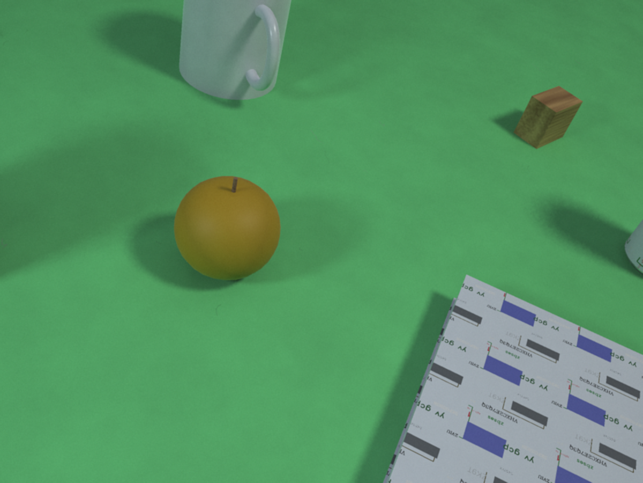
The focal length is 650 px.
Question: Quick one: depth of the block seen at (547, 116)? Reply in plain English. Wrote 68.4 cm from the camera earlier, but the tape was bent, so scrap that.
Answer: I'd say 59.6 cm.

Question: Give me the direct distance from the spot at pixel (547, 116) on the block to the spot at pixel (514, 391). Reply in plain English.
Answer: Straight line: 31.4 cm.

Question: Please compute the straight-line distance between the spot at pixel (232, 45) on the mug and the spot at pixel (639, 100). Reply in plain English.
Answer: About 48 cm.

